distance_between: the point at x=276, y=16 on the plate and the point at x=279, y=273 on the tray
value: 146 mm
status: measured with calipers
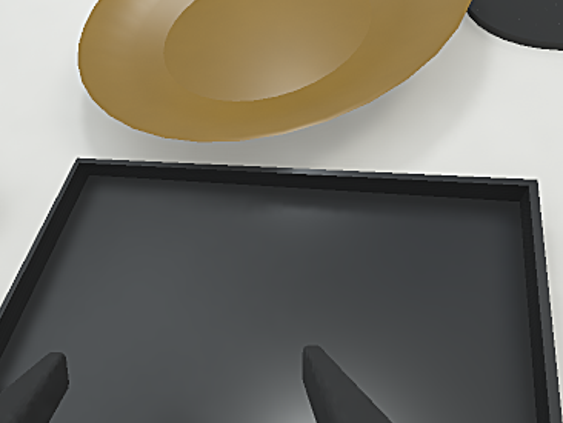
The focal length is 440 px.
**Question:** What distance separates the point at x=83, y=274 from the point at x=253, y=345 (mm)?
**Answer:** 74

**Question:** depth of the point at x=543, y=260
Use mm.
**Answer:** 136

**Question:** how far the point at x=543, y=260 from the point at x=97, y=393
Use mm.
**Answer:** 142

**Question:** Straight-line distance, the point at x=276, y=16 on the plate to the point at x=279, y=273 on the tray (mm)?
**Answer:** 146

